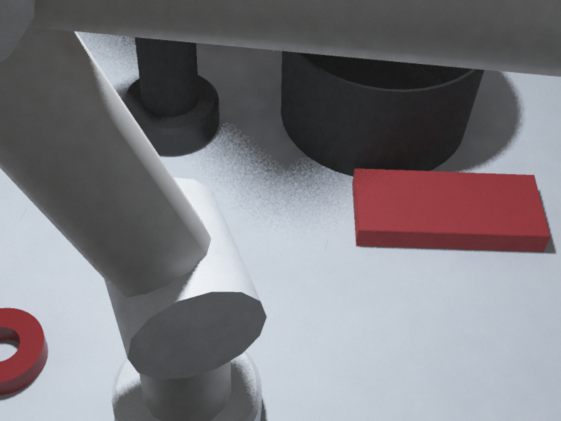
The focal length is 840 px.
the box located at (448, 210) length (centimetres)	17.4
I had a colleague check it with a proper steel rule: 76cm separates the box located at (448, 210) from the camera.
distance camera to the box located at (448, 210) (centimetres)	76
